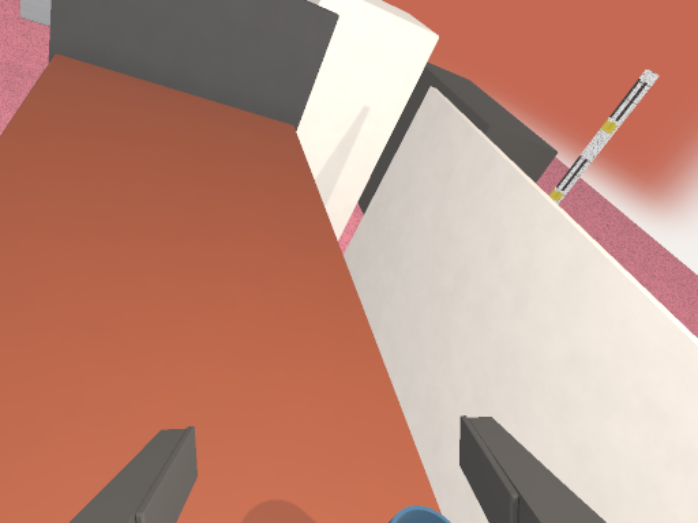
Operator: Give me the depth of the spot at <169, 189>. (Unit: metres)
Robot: About 0.707 meters
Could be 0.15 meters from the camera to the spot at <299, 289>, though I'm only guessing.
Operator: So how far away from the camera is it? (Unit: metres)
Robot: About 0.65 meters
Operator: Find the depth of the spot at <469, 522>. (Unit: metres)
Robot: About 0.836 meters
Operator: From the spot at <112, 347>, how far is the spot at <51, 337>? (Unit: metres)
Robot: About 0.055 meters
